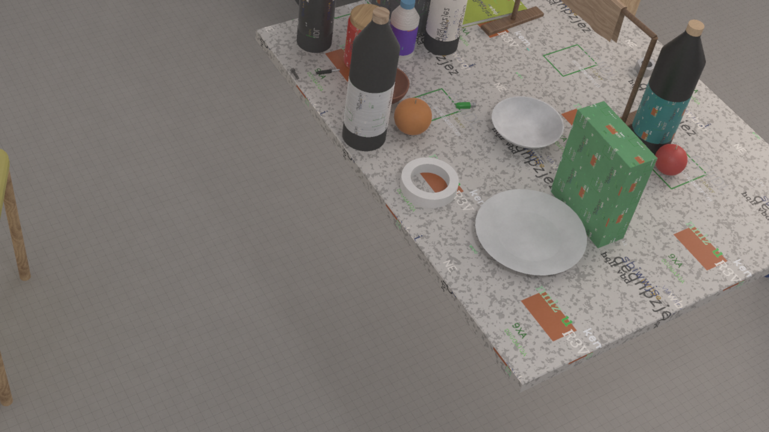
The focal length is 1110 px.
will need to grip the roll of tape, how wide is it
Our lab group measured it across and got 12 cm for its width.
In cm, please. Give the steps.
Real size ≈ 12.0 cm (your figure)
Answer: 12.0 cm
